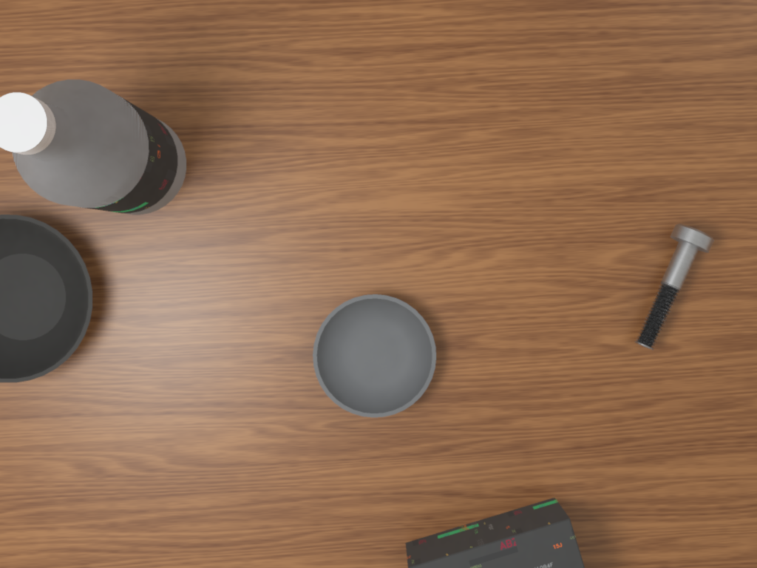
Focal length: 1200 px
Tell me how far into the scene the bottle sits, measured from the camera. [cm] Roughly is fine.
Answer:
around 68 centimetres
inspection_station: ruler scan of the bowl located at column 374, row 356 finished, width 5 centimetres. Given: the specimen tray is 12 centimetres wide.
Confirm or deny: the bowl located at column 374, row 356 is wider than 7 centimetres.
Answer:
nope
